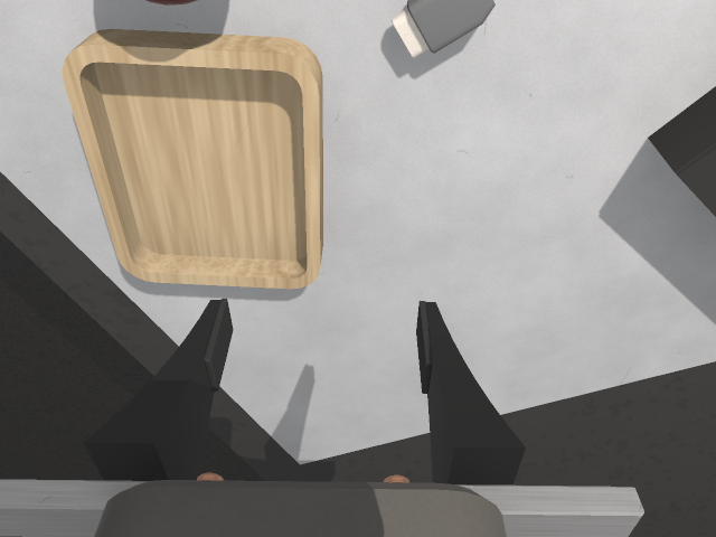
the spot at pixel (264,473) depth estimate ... 392 mm.
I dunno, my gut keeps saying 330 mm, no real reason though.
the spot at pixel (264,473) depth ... 392 mm.
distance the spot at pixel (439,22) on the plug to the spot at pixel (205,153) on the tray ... 103 mm.
